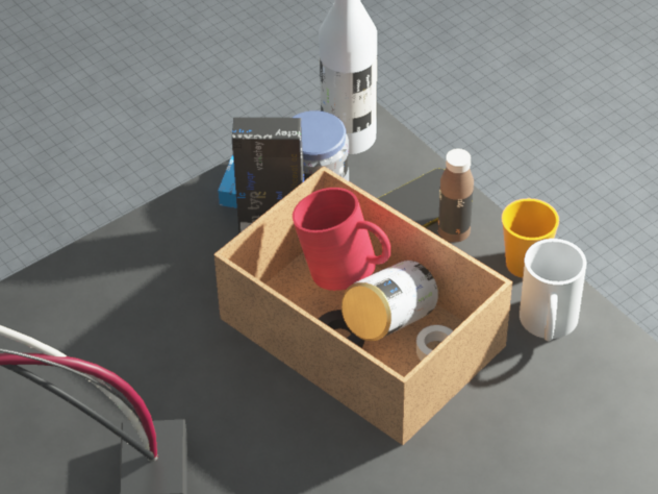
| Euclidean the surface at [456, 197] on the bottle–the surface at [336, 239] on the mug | 21 centimeters |
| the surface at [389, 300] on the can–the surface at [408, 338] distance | 10 centimeters |
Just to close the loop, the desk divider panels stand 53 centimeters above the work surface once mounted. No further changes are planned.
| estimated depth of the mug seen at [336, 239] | 202 centimeters |
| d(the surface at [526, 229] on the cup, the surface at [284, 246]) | 31 centimeters |
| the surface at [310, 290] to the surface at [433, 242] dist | 19 centimeters |
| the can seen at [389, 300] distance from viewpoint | 202 centimeters |
